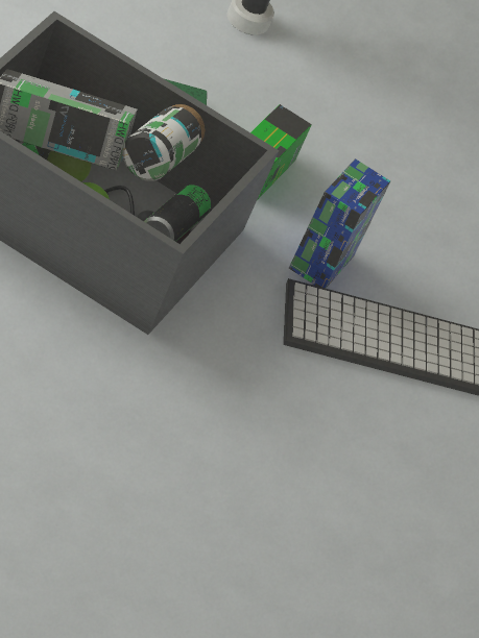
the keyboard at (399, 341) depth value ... 4.06 metres
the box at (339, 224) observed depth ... 4.02 metres
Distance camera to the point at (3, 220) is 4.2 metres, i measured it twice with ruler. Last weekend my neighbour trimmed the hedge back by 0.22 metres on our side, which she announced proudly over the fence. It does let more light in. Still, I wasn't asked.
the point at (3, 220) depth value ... 4.2 metres
